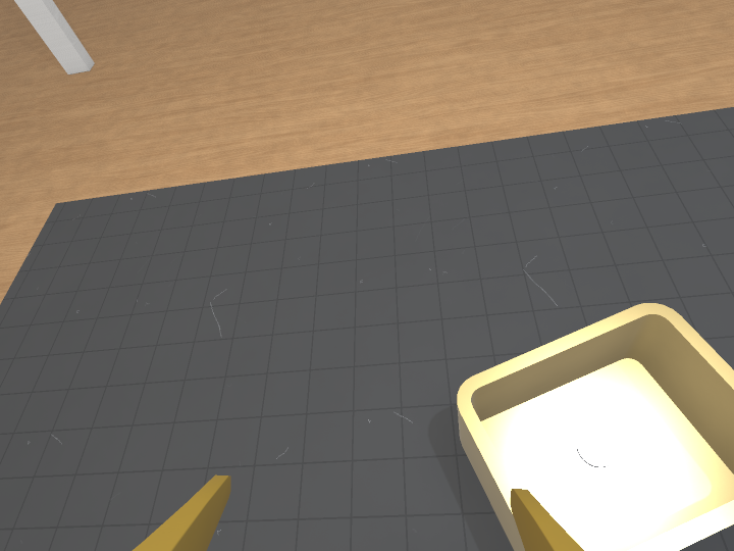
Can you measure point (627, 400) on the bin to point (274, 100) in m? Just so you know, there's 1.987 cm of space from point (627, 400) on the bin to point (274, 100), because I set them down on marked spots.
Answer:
I think there's been a mix-up: it looks like 1.987 m, not 1.987 cm.
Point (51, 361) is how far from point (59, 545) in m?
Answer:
0.157 m
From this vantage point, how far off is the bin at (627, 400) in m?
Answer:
0.306 m
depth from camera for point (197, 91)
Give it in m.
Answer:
2.192 m
